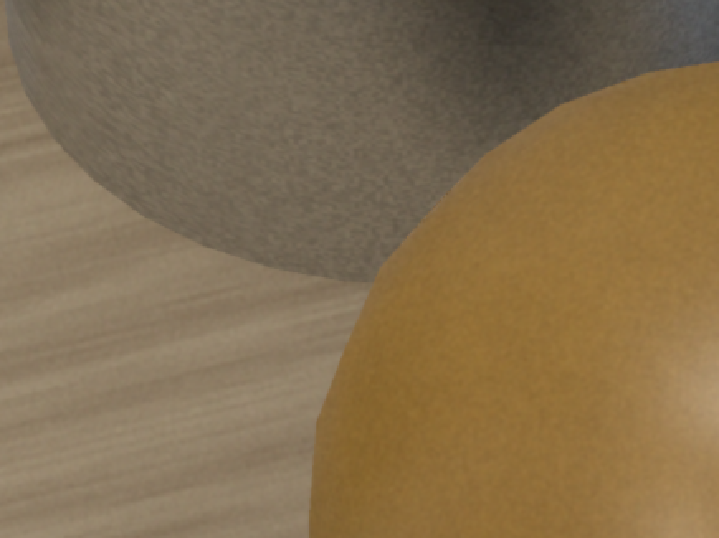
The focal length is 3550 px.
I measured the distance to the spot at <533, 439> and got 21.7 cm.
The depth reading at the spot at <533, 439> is 21.7 cm.
